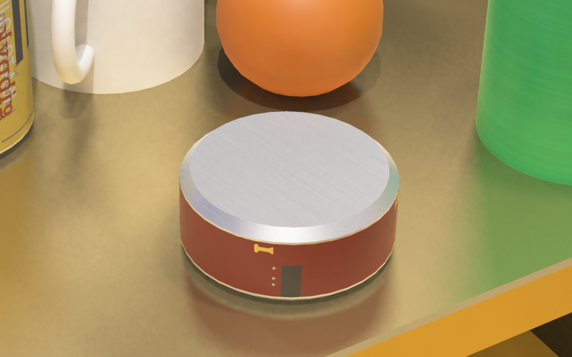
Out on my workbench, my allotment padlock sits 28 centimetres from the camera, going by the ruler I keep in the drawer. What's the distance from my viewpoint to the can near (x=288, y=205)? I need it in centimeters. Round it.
roughly 66 centimetres
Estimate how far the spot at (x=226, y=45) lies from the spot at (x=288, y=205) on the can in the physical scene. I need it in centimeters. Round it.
roughly 13 centimetres
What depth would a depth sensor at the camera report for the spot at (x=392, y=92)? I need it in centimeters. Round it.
roughly 79 centimetres
